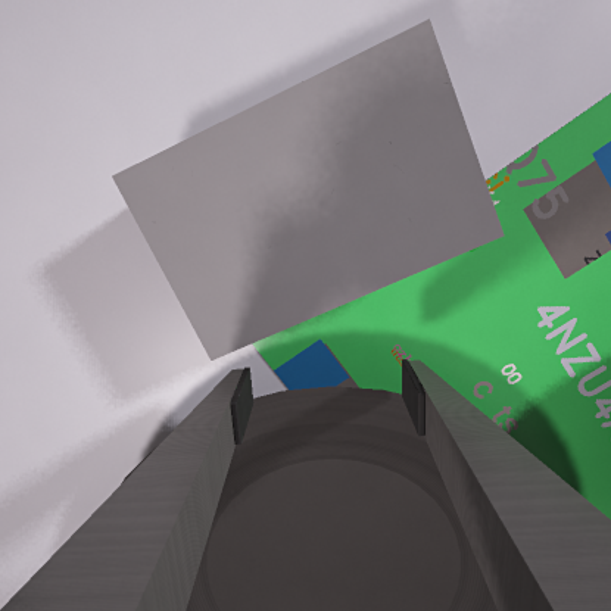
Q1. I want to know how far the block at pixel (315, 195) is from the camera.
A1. 4 in

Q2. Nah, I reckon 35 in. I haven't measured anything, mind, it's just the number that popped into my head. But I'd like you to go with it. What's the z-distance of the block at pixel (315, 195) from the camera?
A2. 4 in

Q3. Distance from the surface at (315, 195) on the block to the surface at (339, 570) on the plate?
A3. 6 in

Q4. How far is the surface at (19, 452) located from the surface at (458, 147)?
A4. 8 in

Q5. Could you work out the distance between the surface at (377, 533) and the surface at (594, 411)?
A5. 4 in

